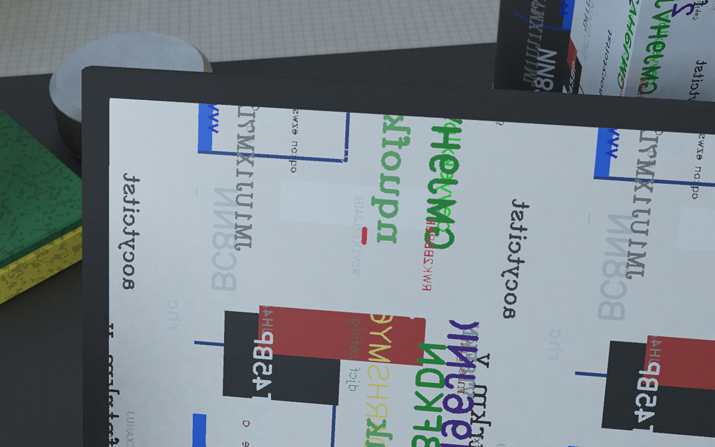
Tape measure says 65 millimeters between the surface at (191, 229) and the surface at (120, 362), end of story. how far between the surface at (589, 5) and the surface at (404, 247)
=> Approximately 181 millimeters
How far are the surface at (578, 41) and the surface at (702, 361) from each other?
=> Approximately 197 millimeters
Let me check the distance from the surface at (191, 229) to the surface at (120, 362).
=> 65 millimeters
